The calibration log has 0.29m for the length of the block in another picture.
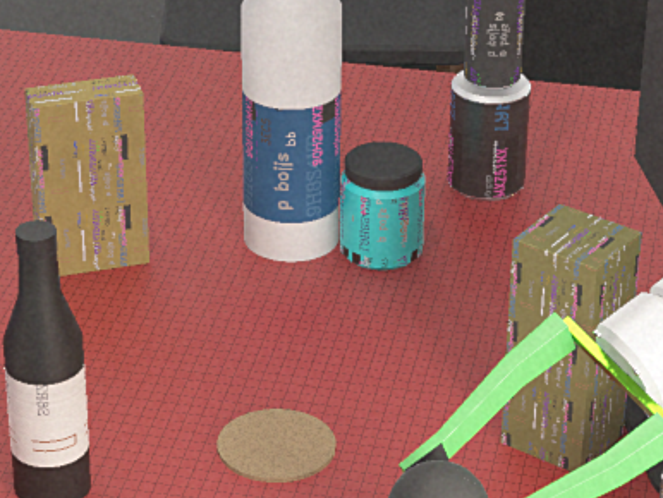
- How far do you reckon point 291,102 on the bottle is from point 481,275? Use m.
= 0.24
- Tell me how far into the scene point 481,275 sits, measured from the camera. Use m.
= 2.05
